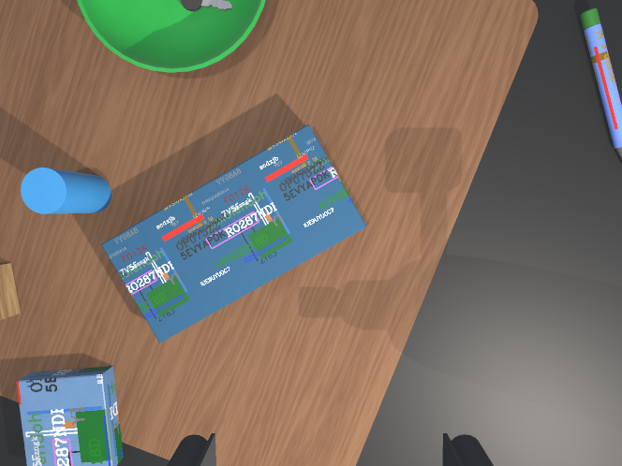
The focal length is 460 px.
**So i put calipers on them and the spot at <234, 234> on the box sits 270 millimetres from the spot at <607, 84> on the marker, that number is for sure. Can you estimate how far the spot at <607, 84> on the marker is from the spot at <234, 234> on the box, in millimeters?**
270 millimetres

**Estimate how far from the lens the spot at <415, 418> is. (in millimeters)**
approximately 335 millimetres

